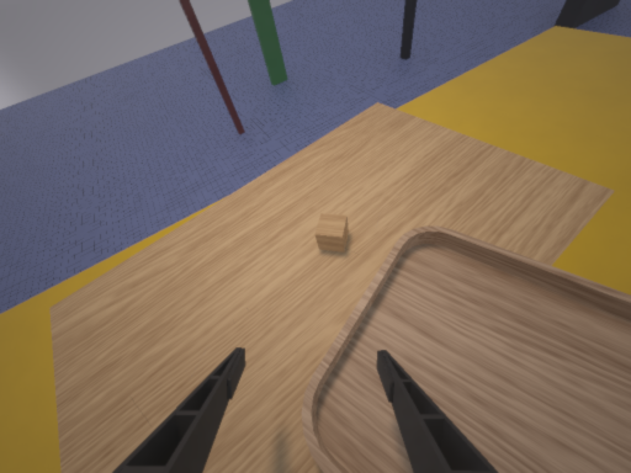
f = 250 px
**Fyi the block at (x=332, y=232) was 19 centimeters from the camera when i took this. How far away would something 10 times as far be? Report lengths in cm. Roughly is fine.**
190

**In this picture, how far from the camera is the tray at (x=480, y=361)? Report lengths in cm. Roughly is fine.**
14

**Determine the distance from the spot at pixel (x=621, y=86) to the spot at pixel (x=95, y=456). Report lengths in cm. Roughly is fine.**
55

